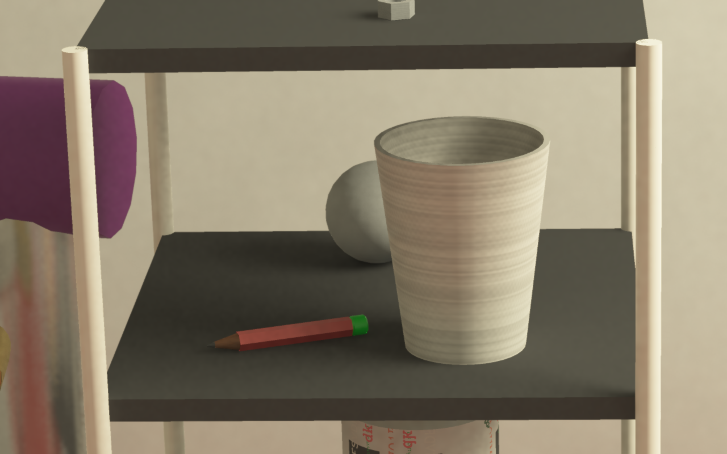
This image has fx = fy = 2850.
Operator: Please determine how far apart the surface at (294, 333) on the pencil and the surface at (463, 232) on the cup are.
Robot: About 0.12 m.
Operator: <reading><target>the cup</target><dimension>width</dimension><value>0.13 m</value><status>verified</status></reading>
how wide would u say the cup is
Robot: 0.13 m.
